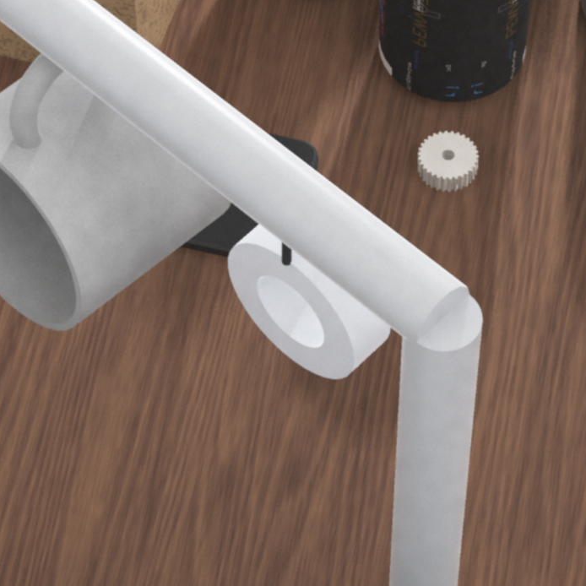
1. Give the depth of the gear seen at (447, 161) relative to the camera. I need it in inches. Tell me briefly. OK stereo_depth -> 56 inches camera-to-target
The depth is 56 inches.
